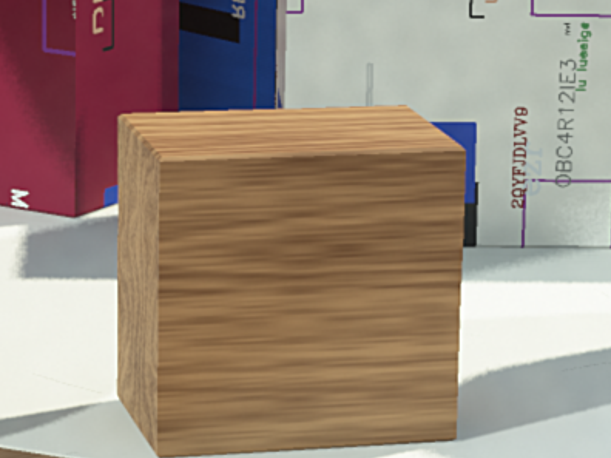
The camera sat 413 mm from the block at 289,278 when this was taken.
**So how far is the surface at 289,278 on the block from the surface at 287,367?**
12 mm

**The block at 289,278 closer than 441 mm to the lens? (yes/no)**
Yes.

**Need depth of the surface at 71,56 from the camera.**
That's 532 mm.

